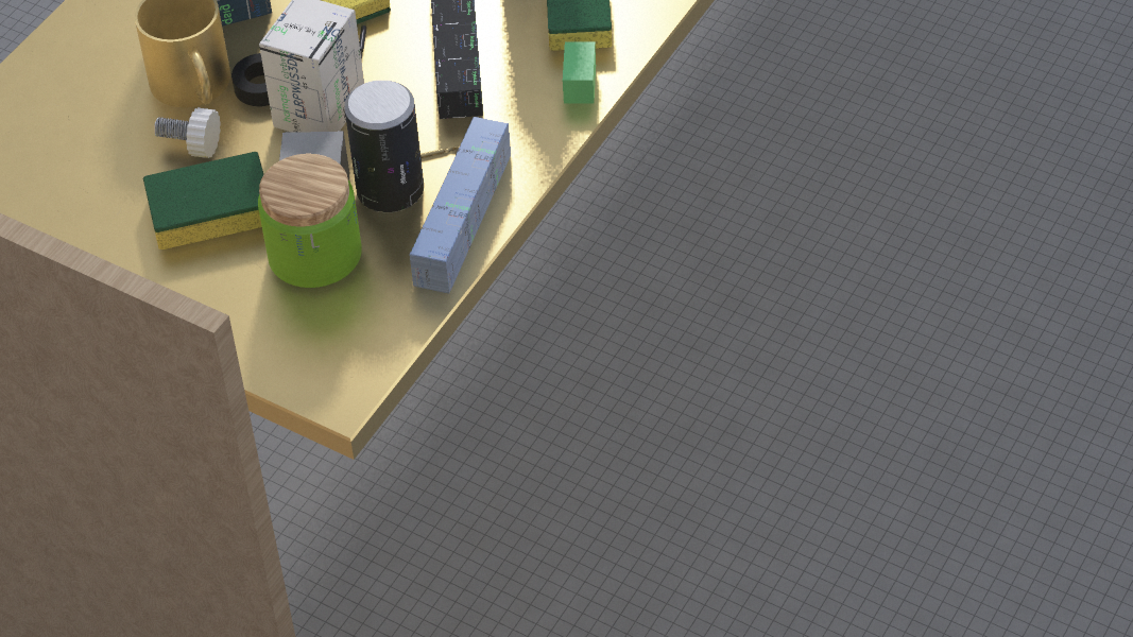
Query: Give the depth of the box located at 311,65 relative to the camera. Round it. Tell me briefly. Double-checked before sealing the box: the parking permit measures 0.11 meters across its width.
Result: The distance from the camera to the box located at 311,65 is 2.4 meters.
